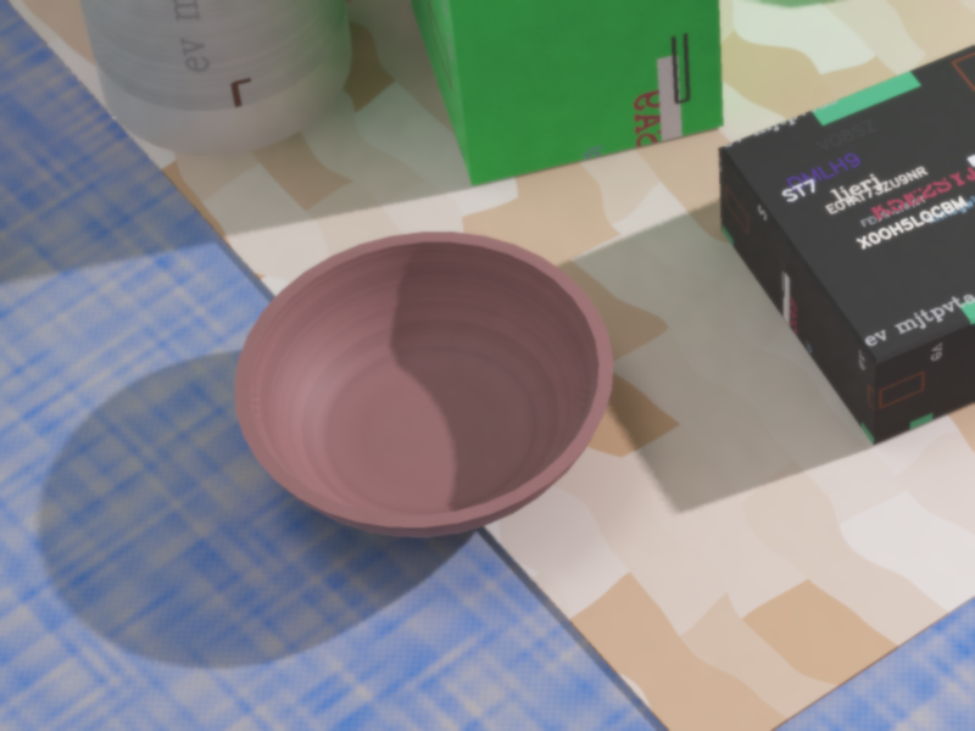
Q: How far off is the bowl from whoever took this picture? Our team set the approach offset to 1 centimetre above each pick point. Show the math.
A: True size ~ 7.9 cm
Endpoints: (234, 384), (611, 384)
Apparent size = 611 - 234 = 377 px
Focal length ~ 3320 px
Distance from the camera = focal length * true size / apparent size = 3320 * 7.9 / 377 = 69.6 cm
